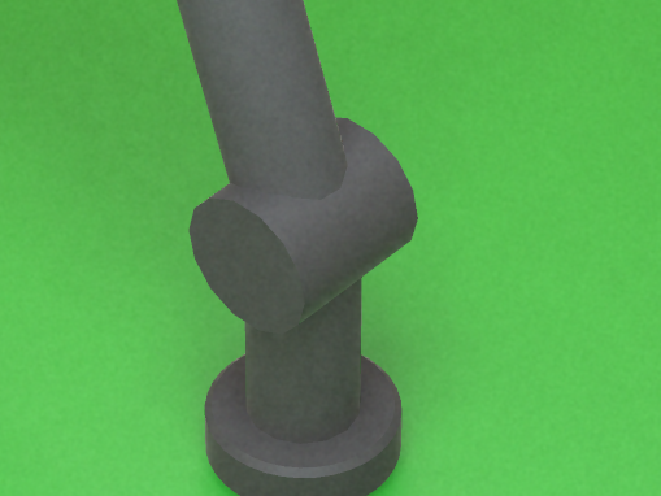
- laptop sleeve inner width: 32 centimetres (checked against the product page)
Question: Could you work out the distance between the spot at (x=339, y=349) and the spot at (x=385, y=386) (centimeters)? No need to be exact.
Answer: 8

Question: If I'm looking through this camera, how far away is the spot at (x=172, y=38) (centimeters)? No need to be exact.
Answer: 284

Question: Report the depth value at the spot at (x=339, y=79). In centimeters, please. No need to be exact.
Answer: 281

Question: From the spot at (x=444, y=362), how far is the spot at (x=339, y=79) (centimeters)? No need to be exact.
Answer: 26

